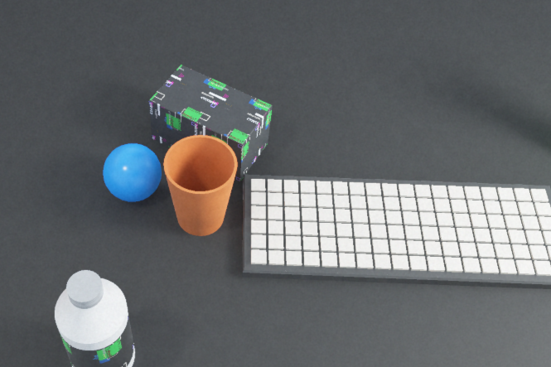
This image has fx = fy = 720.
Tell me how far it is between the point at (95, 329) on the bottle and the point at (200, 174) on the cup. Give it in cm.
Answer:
The straight-line distance between the point at (95, 329) on the bottle and the point at (200, 174) on the cup is 24.7 cm.
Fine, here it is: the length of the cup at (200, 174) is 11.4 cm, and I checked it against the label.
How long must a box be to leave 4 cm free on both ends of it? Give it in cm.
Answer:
Going by the figure you gave, it's 19.4 cm.
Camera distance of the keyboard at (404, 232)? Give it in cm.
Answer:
The z-distance from the camera to the keyboard at (404, 232) is 79.9 cm.
